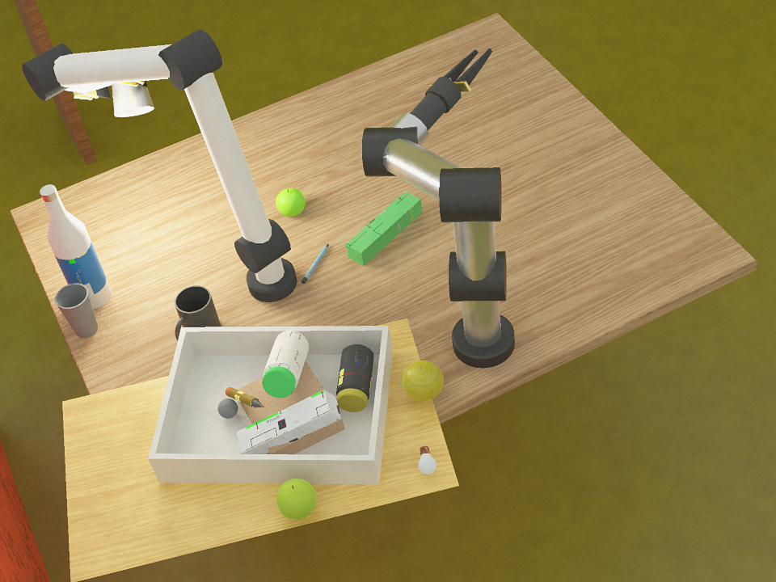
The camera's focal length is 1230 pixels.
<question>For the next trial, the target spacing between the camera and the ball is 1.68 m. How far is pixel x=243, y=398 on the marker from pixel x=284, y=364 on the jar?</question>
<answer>roughly 0.1 m</answer>
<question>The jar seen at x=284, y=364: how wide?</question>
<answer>roughly 0.06 m</answer>
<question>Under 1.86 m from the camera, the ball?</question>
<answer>no</answer>
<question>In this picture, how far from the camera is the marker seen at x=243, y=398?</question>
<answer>roughly 2.21 m</answer>
